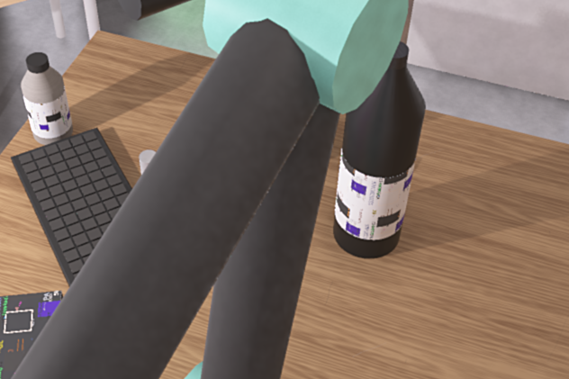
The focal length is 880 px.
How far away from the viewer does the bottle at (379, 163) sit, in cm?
around 100.4 cm
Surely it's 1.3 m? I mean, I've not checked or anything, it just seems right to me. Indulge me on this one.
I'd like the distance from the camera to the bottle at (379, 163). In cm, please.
around 100.4 cm
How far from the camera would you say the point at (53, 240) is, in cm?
around 112.3 cm
